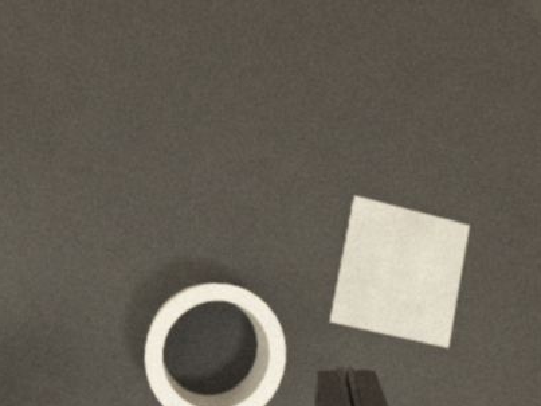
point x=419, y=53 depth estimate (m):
0.487
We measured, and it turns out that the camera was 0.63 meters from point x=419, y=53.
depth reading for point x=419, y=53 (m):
0.63
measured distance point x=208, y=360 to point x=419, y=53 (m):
0.419
